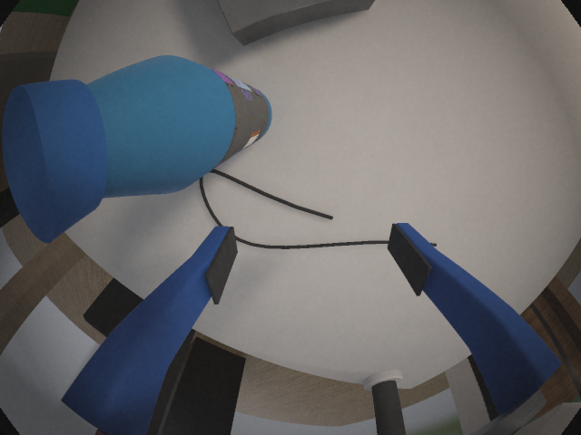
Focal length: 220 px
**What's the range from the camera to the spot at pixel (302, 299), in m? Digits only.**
0.239

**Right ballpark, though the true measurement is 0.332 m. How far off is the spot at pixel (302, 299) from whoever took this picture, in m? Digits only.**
0.332

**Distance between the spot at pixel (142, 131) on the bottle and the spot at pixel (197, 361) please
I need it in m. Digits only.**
2.456

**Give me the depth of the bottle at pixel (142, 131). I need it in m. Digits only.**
0.049

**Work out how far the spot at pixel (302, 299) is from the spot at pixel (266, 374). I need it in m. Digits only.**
2.816

